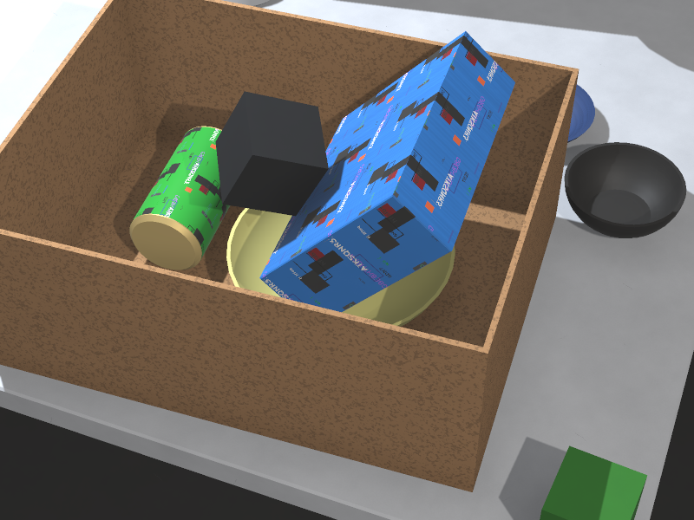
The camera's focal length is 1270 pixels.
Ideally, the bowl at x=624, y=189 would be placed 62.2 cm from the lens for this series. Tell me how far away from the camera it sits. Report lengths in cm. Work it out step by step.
True size ~ 10.3 cm
Edge pixels: (566, 190), (685, 190)
Size in the image = 685 - 566 = 119 px
Distance from the camera = focal length * true size / size in the image = 1270 * 10.3 / 119 = 109.9 cm
